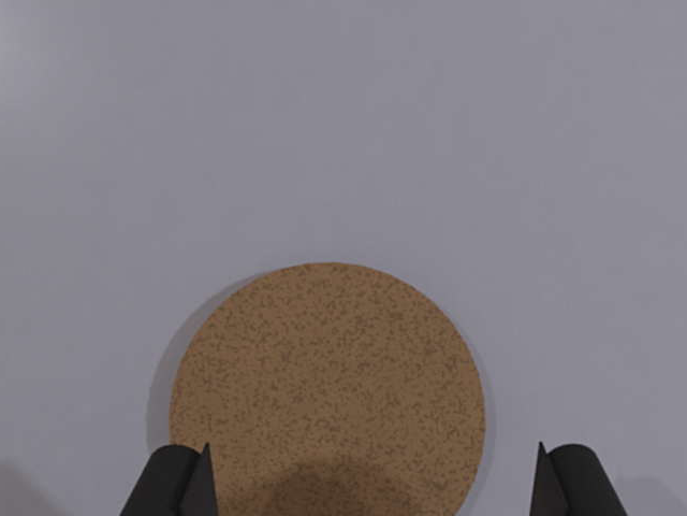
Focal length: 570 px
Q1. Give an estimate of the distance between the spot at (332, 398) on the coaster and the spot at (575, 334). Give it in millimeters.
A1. about 71 millimeters

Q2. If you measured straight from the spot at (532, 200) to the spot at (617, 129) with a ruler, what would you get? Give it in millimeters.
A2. about 32 millimeters

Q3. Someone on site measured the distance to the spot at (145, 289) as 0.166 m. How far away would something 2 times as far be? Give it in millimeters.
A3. 332 millimeters

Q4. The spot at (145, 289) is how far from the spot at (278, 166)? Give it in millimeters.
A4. about 52 millimeters

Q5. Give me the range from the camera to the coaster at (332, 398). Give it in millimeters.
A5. about 158 millimeters

